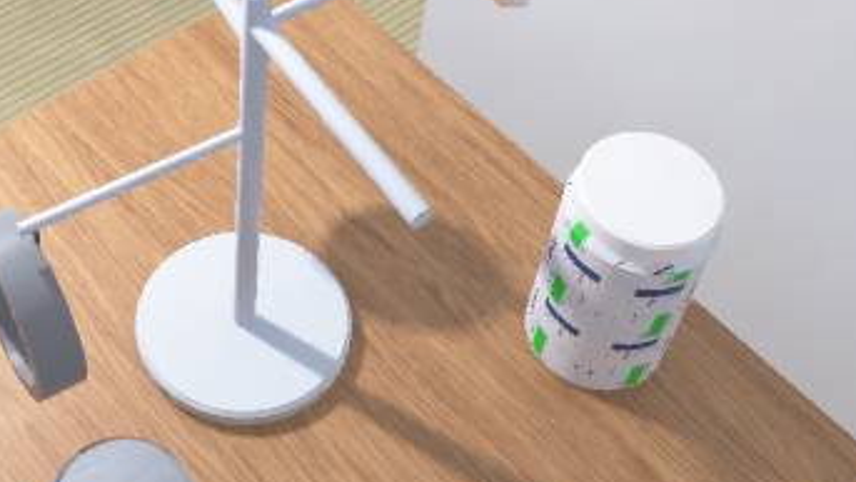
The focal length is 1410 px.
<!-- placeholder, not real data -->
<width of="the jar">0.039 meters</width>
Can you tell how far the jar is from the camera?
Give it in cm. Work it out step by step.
Physical size ≈ 8.0 cm
Opposite edges: (554, 227), (691, 294)
Apparent size = √((691 - 554)² + (294 - 227)²) = 153 px
Distance from the camera = focal length × physical size / apparent size = 1410 × 8.0 / 153 = 73.7 cm
